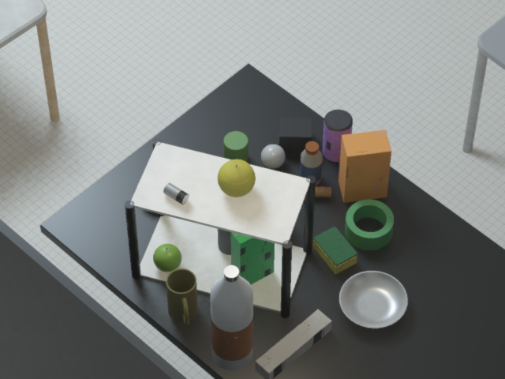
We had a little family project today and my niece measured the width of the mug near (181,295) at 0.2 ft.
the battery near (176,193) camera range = 11.2 ft
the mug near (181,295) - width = 0.2 ft
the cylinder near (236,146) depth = 12.3 ft
